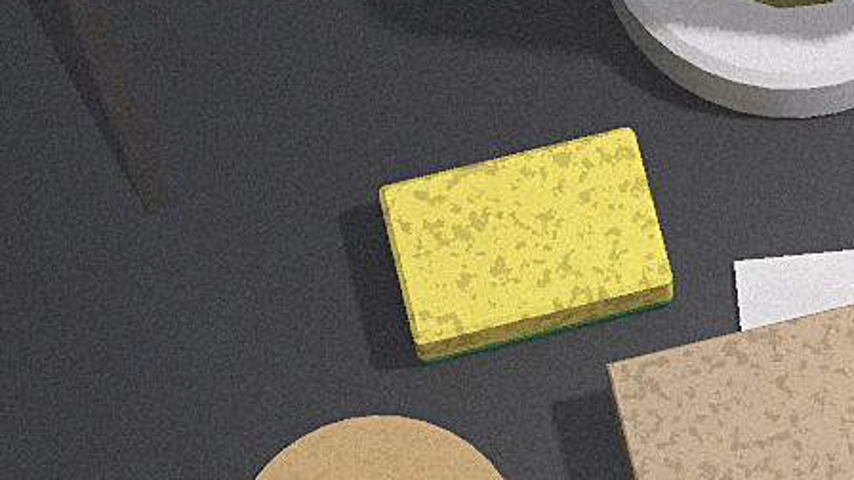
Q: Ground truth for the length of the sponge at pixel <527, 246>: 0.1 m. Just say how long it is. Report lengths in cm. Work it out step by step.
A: Real size ≈ 10.0 cm (from the question)
So the length is 10.0 cm.
